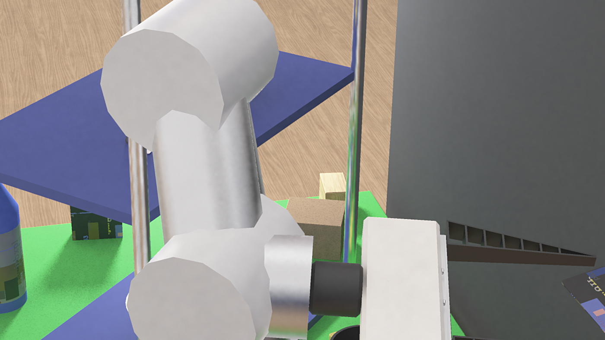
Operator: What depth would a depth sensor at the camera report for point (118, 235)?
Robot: approx. 176.9 centimeters
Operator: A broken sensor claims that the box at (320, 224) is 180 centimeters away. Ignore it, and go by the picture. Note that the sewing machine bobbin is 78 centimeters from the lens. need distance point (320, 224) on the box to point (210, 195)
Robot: approx. 75.9 centimeters
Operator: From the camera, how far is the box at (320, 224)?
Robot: approx. 170.6 centimeters
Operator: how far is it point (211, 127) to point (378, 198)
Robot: approx. 278.9 centimeters
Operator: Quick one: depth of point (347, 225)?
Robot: approx. 160.3 centimeters
